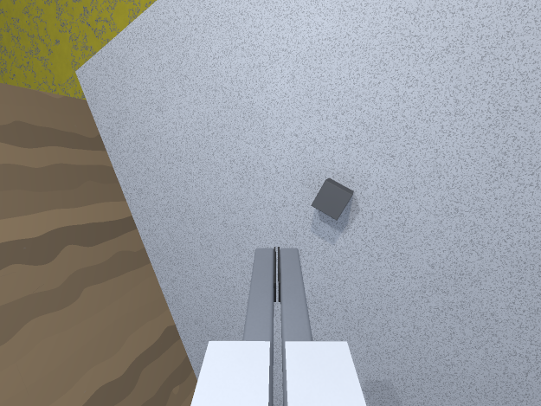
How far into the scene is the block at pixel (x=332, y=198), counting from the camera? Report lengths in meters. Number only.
0.331
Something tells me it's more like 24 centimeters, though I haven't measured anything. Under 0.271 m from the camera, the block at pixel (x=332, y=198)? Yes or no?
No
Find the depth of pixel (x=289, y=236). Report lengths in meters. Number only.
0.405
